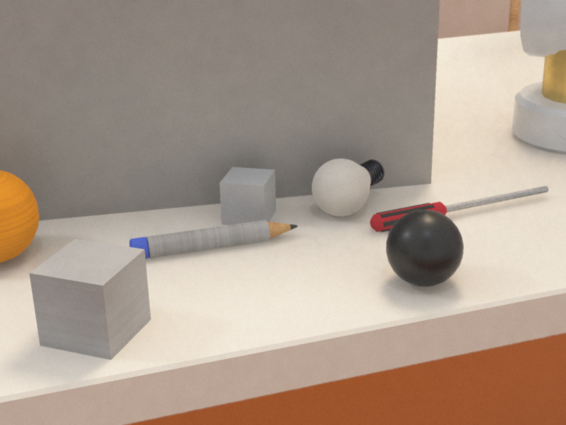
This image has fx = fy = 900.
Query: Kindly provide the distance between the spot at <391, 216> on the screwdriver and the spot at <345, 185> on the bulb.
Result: About 0.036 m, straight-line.
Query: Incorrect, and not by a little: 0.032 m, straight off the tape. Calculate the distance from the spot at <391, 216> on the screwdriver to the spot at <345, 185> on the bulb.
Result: Straight line: 0.032 m.
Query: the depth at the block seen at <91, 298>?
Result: That's 0.391 m.
